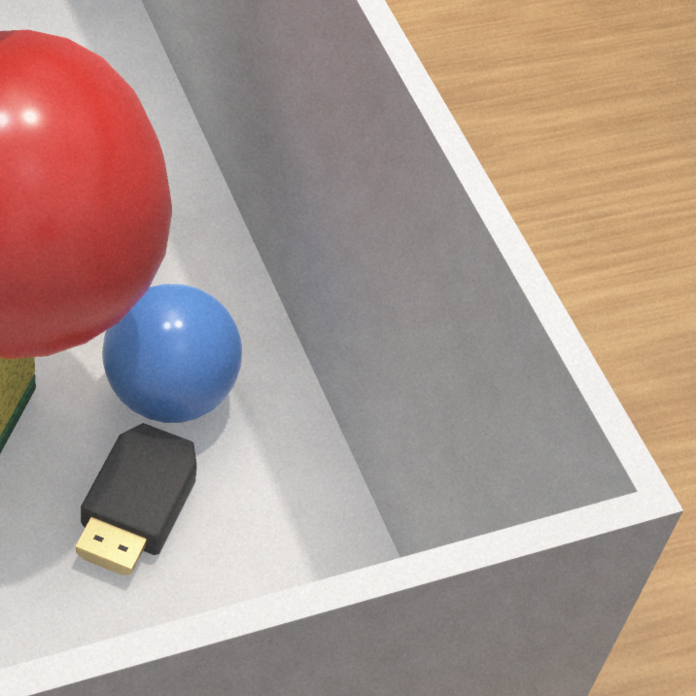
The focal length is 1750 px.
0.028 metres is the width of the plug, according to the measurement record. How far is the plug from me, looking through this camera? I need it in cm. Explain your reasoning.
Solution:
Actual size = 2.8 cm, as given
Opposite edges: (95, 479), (176, 519)
Size in the image = √((176 - 95)² + (519 - 479)²) = 90 px
Depth = focal length · actual size / size in the image = 1750 · 2.8 / 90 = 54.4 cm
